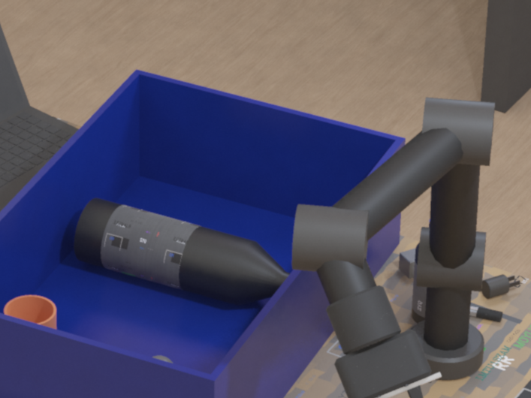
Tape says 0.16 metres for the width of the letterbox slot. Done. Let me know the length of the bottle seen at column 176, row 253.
The longest visible dimension of the bottle seen at column 176, row 253 is 0.3 metres.

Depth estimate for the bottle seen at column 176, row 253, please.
The depth at the bottle seen at column 176, row 253 is 4.1 metres.

